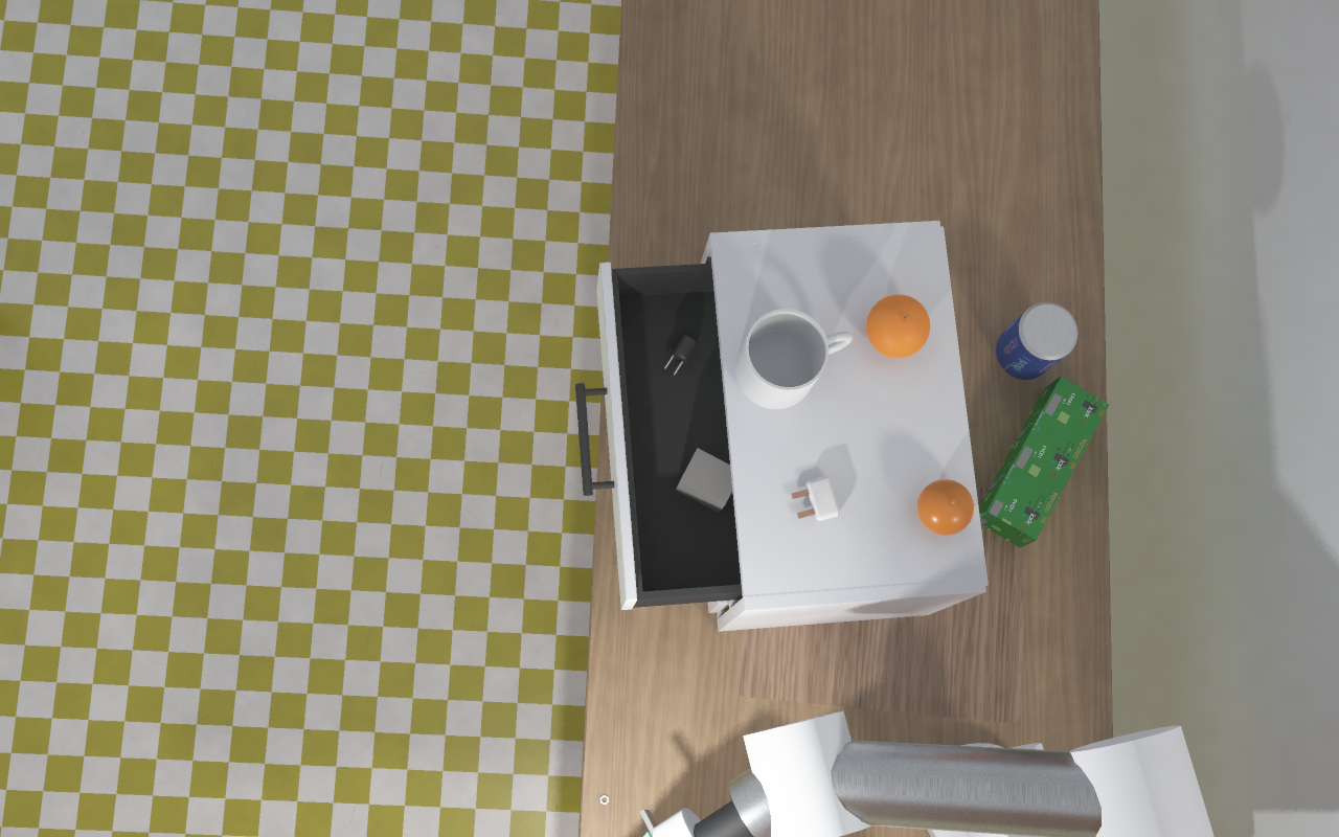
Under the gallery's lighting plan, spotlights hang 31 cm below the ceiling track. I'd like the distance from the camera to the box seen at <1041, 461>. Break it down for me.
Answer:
Real span ~ 7.8 cm
Edges: (1013, 447), (1069, 477)
Span in pixels = sqrt((1069 - 1013)**2 + (477 - 447)**2) = 64 px
Focal length ~ 1600 px
Distance from the camera = focal length * real span / span in pixels = 1600 * 7.8 / 64 = 195.0 cm
